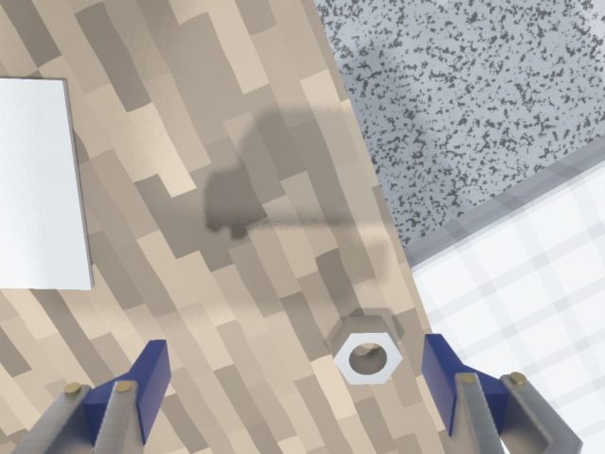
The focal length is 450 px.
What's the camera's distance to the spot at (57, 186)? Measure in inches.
9
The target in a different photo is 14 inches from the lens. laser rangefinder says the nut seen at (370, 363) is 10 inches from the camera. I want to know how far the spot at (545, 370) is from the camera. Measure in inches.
11
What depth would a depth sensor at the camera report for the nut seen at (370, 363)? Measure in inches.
10
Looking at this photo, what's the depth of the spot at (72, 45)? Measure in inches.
8
